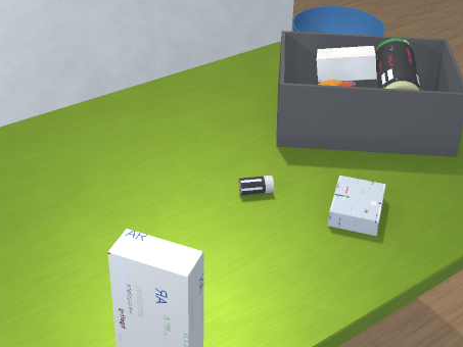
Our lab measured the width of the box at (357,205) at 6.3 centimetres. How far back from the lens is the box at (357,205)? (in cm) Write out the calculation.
Real size = 6.3 cm (from the question)
Endpoints: (332, 200), (380, 210)
Size in pixels = √((380 − 332)² + (210 − 200)²) = 49 px
Focal length ≈ 700 px
Depth = focal length × real size ÷ size in pixels = 700 × 6.3 ÷ 49 = 90.0 cm
